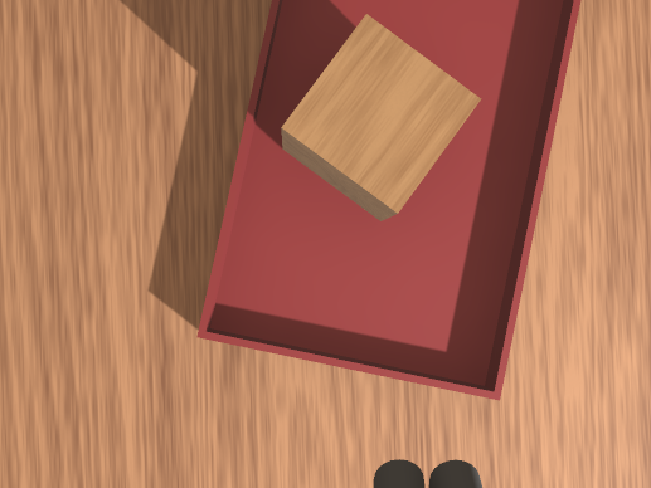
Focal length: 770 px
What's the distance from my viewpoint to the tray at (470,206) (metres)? 0.35 meters
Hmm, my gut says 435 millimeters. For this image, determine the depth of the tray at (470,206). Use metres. 0.35 meters
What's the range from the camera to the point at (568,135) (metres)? 0.356 meters
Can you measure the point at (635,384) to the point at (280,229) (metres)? 0.178 meters
